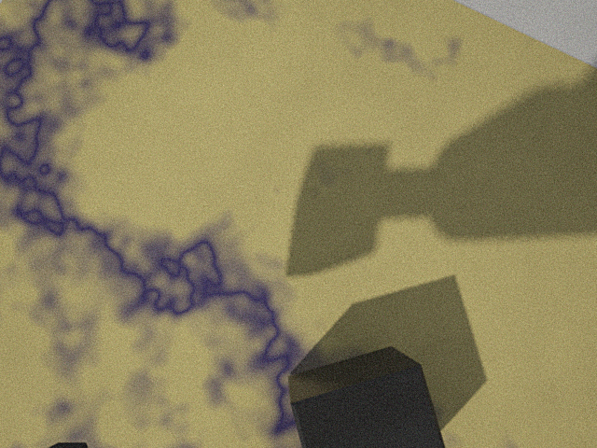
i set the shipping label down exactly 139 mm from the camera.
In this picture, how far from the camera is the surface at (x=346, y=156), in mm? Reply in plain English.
Along the camera's viewing axis, the surface at (x=346, y=156) is 165 mm out.
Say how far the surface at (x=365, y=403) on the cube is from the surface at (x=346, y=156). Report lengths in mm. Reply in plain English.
Taking depth into account, the surface at (x=365, y=403) on the cube and the surface at (x=346, y=156) are 82 mm apart.
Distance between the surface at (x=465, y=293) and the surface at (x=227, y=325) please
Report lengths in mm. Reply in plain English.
The distance from the surface at (x=465, y=293) to the surface at (x=227, y=325) is 81 mm.
